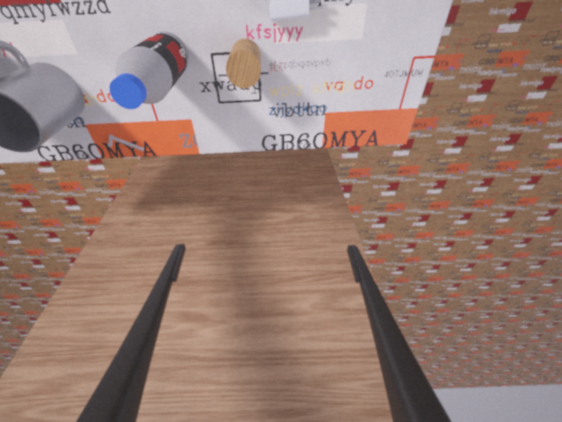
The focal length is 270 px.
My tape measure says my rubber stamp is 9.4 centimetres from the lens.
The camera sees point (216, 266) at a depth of 73.3 centimetres.
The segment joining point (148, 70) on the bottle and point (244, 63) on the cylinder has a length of 10.9 centimetres.
